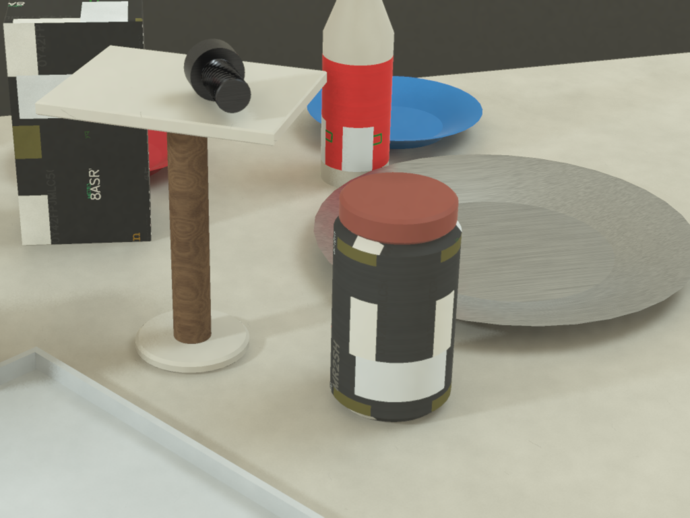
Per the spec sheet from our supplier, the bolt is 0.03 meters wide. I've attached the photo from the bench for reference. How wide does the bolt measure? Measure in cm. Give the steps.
Actual size = 3.0 cm (your figure)
There's nothing to calculate: the width is 3.0 cm.
